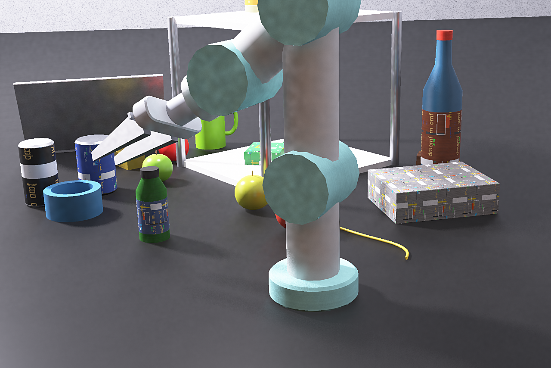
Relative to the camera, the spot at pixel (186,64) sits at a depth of 328.4 centimeters.
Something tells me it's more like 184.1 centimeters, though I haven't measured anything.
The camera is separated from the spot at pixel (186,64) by 328.4 centimeters.
